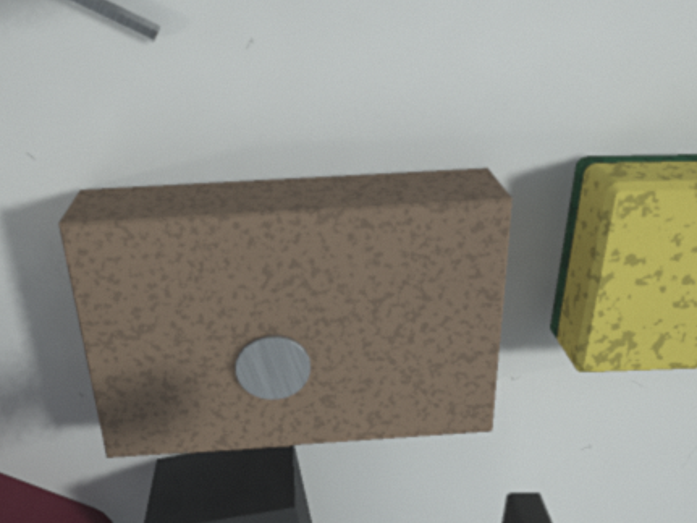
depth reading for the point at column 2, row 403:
243 mm
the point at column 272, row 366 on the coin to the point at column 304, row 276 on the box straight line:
30 mm
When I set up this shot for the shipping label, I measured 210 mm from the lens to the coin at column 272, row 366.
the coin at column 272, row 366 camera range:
210 mm
